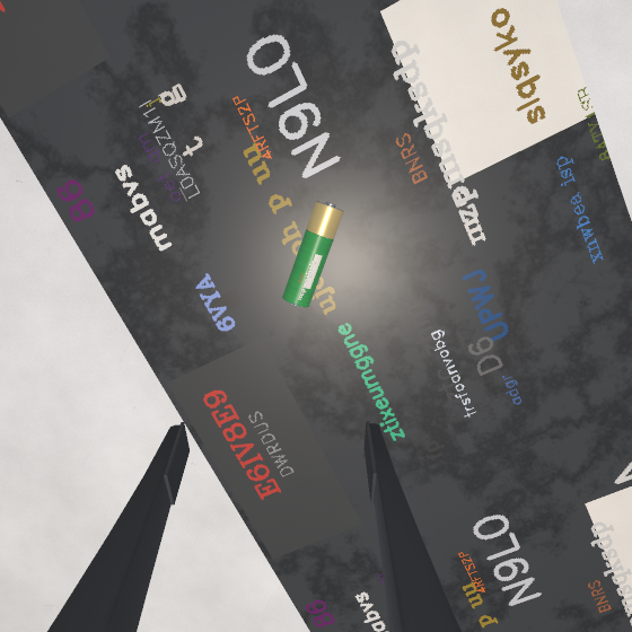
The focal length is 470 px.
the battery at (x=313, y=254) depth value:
0.22 m
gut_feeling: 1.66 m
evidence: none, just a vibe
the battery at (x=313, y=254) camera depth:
0.22 m
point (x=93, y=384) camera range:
0.26 m
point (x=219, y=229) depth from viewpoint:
0.24 m
